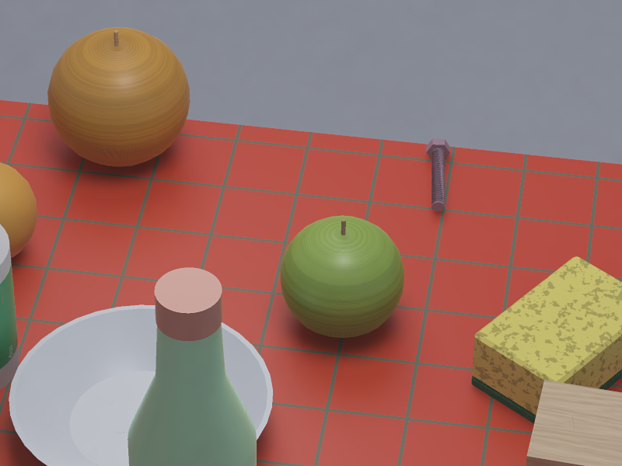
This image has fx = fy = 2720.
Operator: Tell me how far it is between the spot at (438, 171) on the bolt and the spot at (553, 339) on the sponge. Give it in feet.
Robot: My estimate is 0.6 ft.
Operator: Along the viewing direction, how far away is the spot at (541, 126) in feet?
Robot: The camera is 10.1 ft from the spot at (541, 126).
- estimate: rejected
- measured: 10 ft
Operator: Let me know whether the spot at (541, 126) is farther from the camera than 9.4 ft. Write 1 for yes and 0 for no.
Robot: 1
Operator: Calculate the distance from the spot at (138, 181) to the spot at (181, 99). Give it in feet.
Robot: I get 0.2 ft.
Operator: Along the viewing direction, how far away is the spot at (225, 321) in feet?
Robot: 4.9 ft from the camera.
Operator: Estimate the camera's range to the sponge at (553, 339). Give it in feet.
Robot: That's 4.7 ft.
